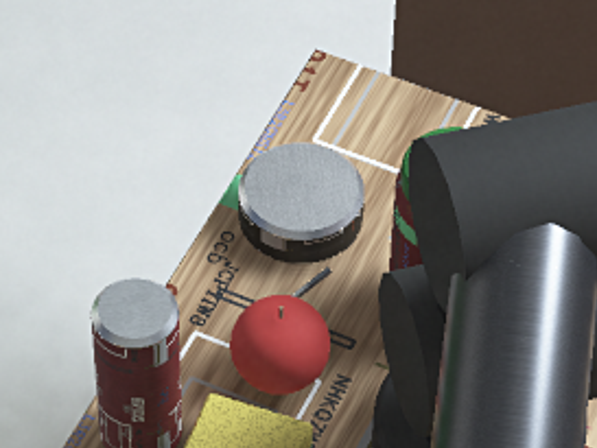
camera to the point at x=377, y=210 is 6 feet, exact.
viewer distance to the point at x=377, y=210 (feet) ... 6
